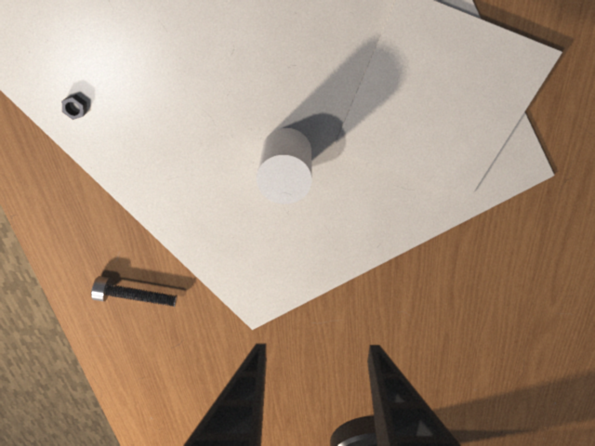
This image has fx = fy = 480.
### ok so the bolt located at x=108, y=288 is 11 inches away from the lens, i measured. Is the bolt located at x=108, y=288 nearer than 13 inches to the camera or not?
yep

